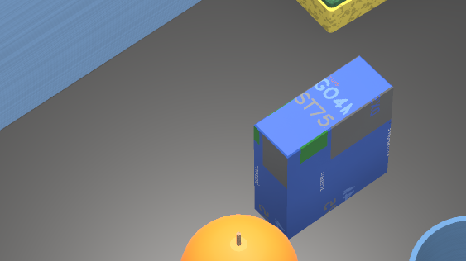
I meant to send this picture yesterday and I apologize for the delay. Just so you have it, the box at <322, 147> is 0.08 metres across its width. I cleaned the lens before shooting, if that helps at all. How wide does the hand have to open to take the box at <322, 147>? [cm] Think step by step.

True size = 8.0 cm (your figure)
Answer: 8.0 cm
